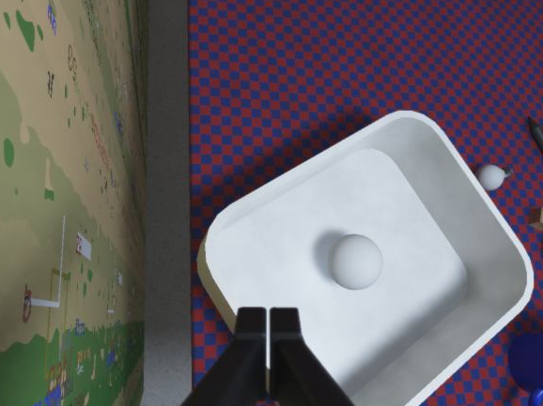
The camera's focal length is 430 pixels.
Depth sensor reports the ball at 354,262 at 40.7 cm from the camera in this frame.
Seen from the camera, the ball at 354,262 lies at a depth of 40.7 cm.
